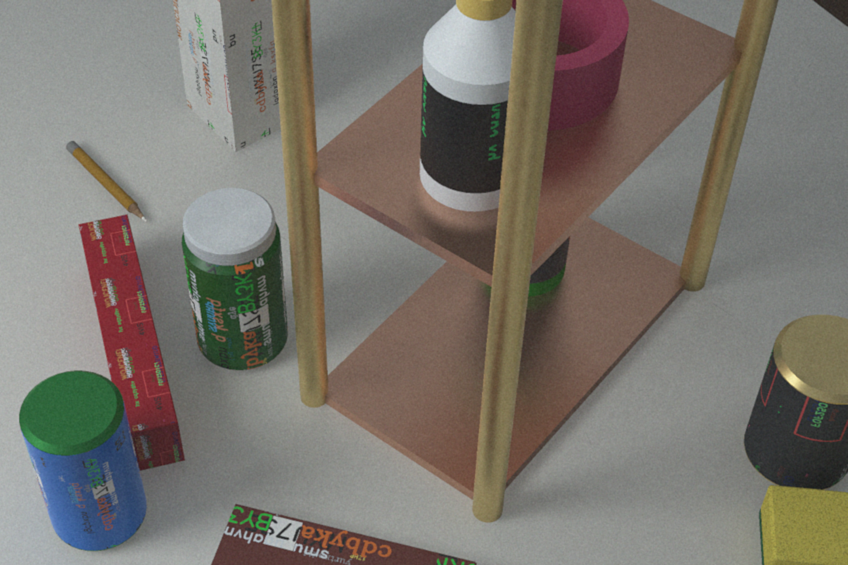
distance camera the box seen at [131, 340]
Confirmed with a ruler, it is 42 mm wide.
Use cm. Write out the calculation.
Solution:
Physical size = 4.2 cm (from the question)
Edges: (105, 348), (156, 336)
Apparent size = √((156 − 105)² + (348 − 336)²) = 52 px
Focal length ≈ 1460 px
Distance = focal length × physical size ÷ apparent size = 1460 × 4.2 ÷ 52 = 117.9 cm
